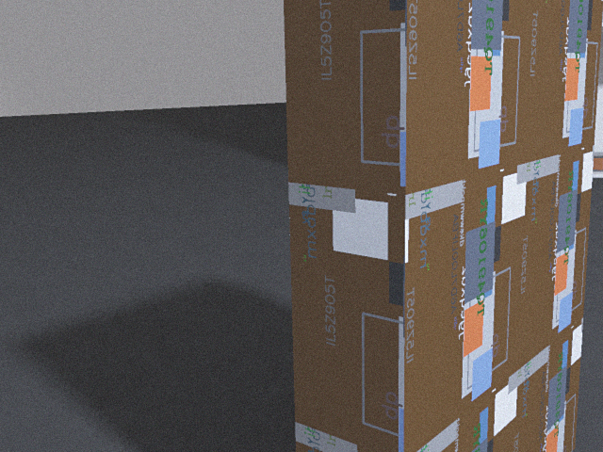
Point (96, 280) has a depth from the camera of 816mm.
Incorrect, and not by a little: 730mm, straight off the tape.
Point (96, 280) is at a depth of 730mm.
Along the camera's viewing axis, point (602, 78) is 1504mm out.
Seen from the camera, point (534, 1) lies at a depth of 270mm.
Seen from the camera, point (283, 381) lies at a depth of 477mm.
